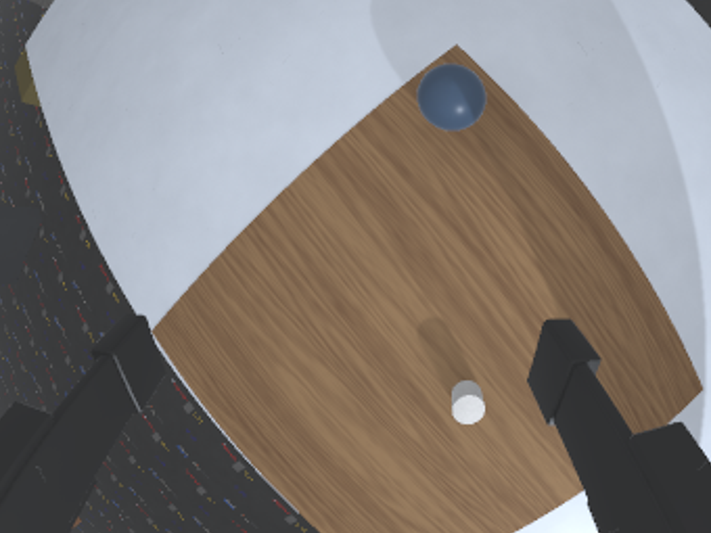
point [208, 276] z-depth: 0.28 m
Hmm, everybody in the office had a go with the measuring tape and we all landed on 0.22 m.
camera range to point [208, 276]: 0.22 m
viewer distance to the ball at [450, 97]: 0.15 m
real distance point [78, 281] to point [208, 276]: 1.27 m
